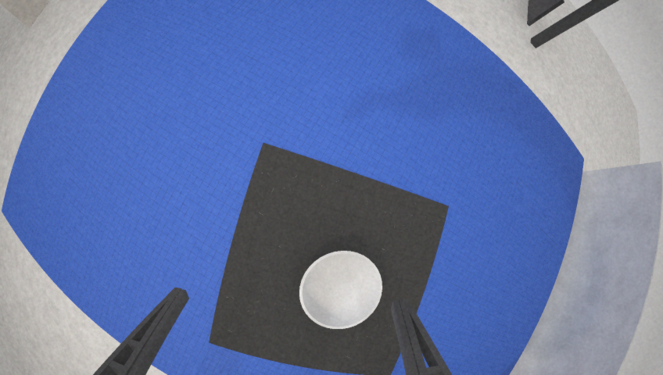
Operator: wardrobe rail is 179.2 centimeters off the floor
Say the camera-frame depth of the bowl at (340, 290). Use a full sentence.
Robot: The camera sees the bowl at (340, 290) at a depth of 29.1 centimeters.
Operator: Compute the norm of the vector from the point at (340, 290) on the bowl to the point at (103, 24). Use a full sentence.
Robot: The Euclidean distance from the point at (340, 290) on the bowl to the point at (103, 24) measures 54.7 centimeters.
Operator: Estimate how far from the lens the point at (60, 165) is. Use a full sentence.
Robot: The distance between the lens and the point at (60, 165) is 23.3 centimeters.
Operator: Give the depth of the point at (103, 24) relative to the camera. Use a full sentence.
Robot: The camera is separated from the point at (103, 24) by 25.1 centimeters.
